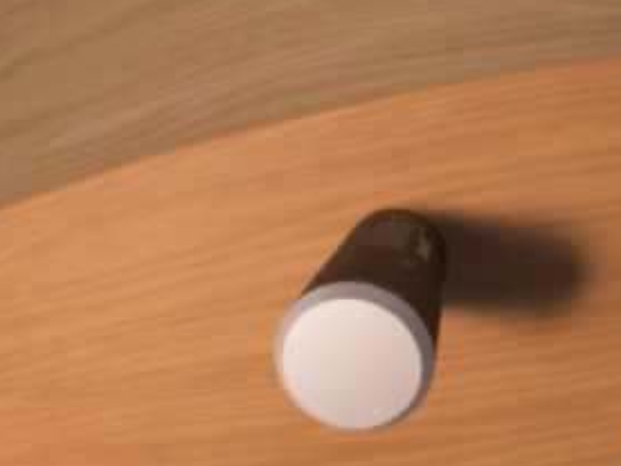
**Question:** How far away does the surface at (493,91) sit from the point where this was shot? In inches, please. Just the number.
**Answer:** 11.6

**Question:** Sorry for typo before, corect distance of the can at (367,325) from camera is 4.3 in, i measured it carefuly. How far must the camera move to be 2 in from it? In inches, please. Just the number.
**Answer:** 2.3

